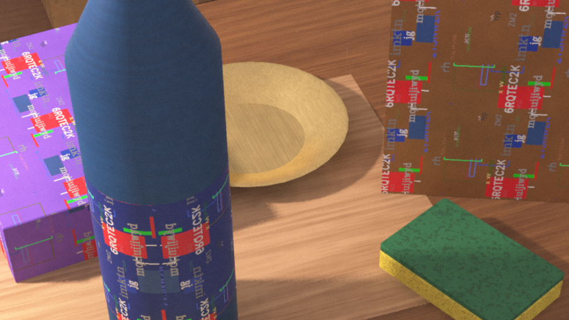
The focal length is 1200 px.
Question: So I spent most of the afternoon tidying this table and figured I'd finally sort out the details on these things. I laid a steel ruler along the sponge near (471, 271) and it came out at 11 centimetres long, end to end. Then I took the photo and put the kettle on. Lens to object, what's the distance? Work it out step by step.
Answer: Physical size = 11.0 cm (from the question)
Edge pixels: (407, 224), (536, 314)
Apparent size = √((536 − 407)² + (314 − 224)²) = 157 px
Depth = focal length × physical size ÷ apparent size = 1200 × 11.0 ÷ 157 = 84.1 cm
